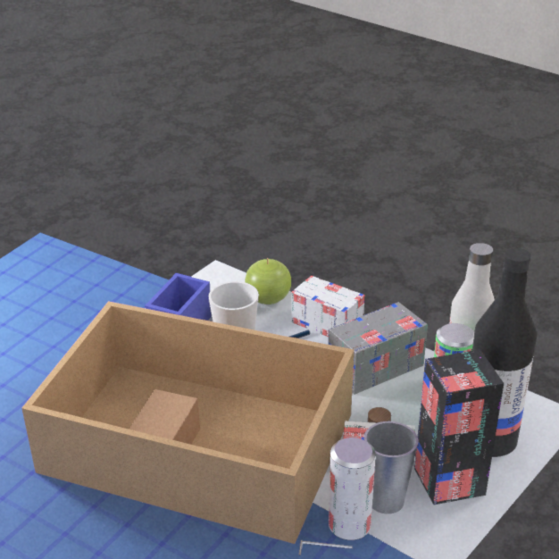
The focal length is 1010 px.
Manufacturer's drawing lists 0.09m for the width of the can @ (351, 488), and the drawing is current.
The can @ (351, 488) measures 0.09m across.
